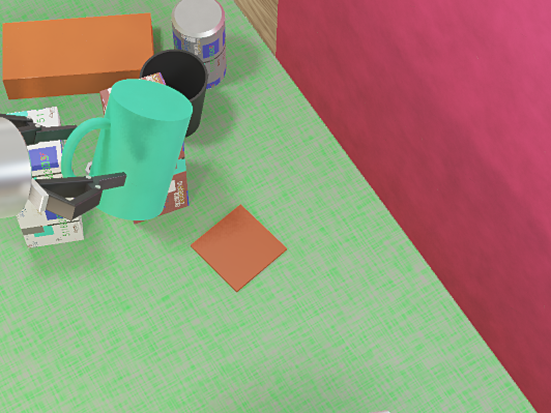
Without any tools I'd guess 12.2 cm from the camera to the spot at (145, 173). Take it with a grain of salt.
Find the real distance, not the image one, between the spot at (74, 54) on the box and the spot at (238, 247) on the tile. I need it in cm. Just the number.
33.3
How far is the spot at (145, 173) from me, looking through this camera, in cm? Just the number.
103.1
